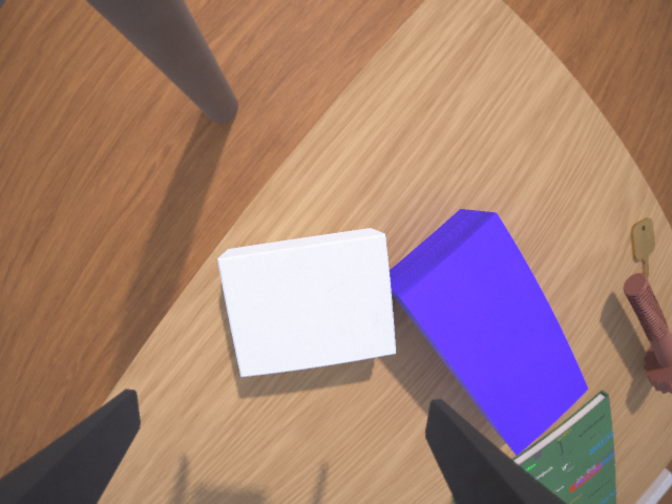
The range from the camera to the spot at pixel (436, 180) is 206 mm.
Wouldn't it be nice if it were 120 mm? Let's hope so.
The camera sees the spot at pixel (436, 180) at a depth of 206 mm.
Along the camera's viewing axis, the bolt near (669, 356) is 217 mm out.
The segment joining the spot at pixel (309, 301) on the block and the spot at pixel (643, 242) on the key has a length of 255 mm.
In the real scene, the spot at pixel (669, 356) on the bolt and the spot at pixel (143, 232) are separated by 1101 mm, point to point.
